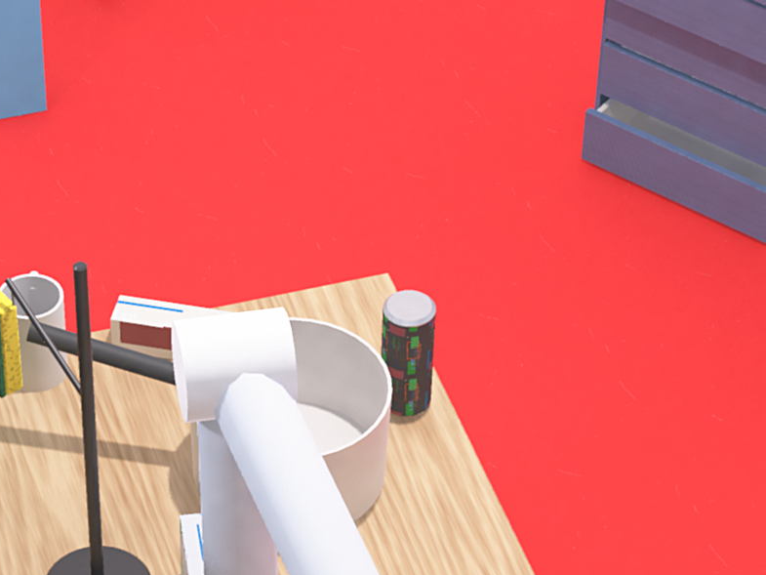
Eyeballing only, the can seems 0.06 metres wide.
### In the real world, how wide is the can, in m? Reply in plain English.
I'd say 0.05 metres.

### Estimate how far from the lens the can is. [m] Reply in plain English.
Somewhere near 3.05 metres.

